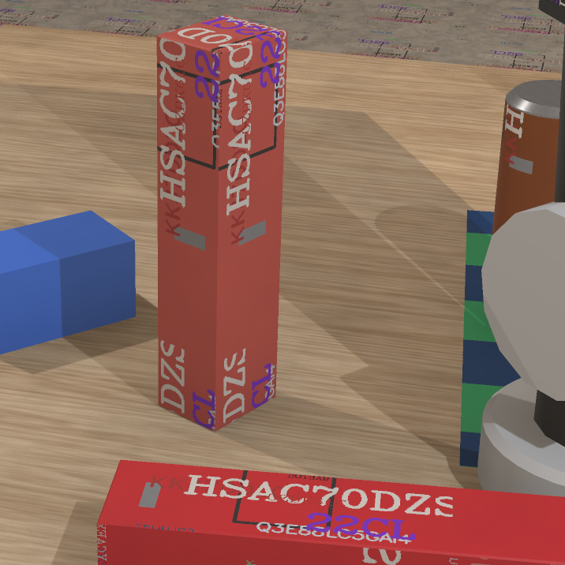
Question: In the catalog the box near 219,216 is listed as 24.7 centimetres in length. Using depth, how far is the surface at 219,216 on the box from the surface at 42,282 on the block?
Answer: It comes to 19 centimetres.

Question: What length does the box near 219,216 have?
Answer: 24.7 centimetres end to end.

